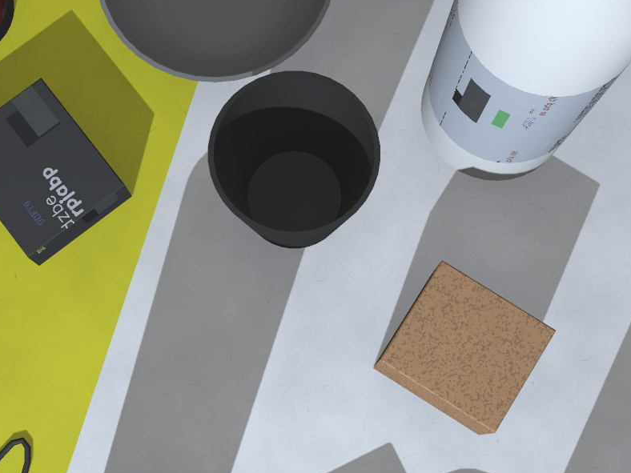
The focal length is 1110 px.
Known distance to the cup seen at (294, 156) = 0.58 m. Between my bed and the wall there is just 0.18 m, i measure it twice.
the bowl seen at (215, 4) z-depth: 0.6 m
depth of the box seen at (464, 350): 0.52 m
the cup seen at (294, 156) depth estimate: 0.58 m
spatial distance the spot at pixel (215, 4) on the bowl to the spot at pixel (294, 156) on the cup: 0.09 m
